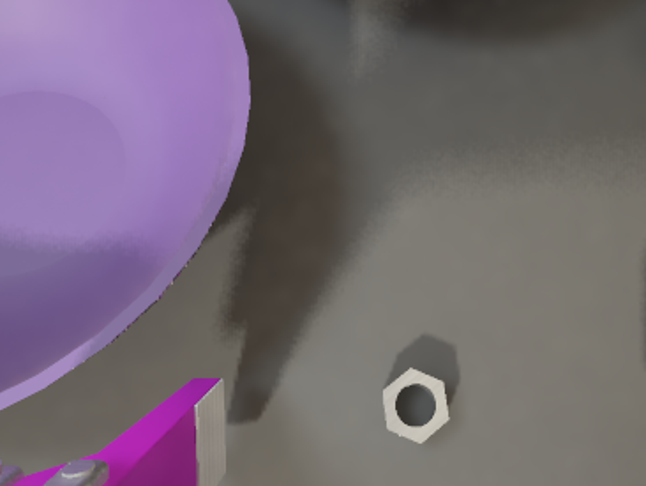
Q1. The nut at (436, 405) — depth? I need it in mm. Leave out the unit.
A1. 147

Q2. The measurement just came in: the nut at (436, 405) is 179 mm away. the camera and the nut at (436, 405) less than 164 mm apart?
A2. no

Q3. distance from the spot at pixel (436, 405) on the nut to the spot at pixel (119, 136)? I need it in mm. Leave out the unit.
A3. 148

